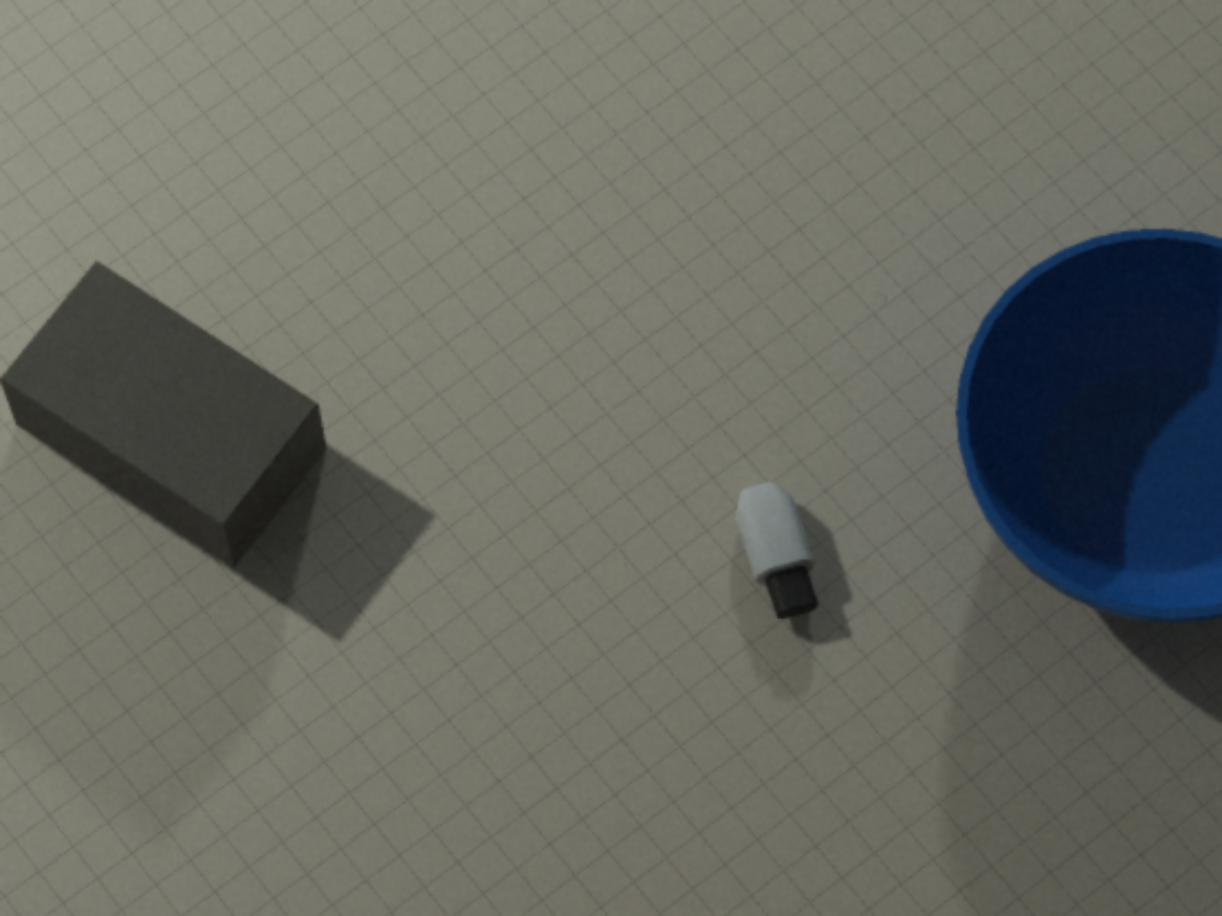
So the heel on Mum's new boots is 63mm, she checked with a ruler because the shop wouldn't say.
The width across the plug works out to 18mm.
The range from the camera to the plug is 1151mm.
